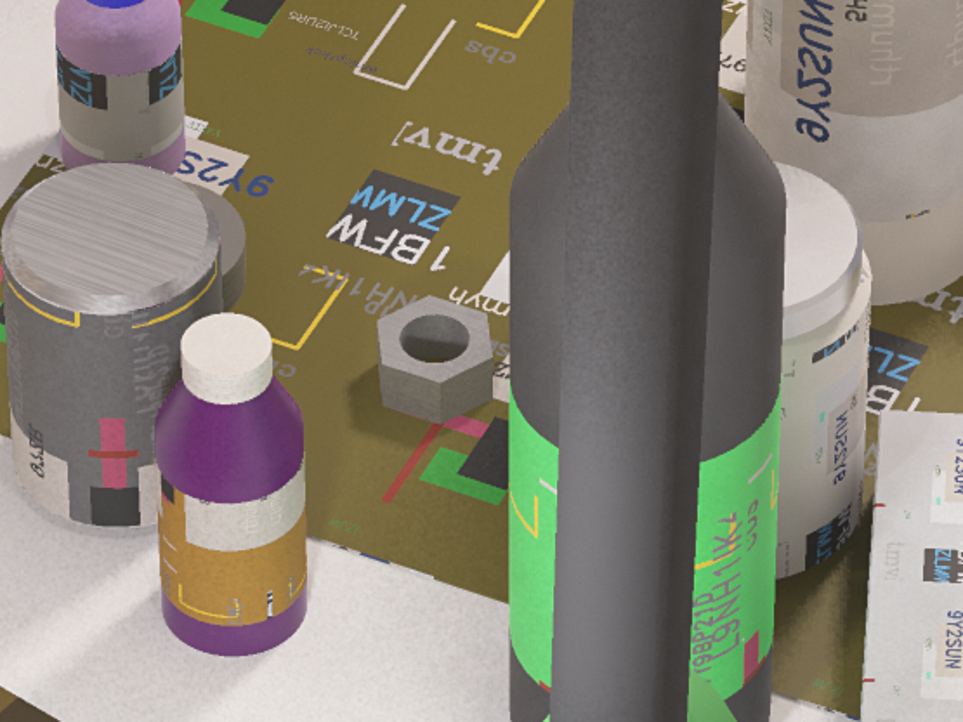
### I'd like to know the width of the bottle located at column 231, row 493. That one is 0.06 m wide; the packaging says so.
0.06 m

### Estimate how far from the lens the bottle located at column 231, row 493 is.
3.49 m

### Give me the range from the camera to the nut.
3.68 m

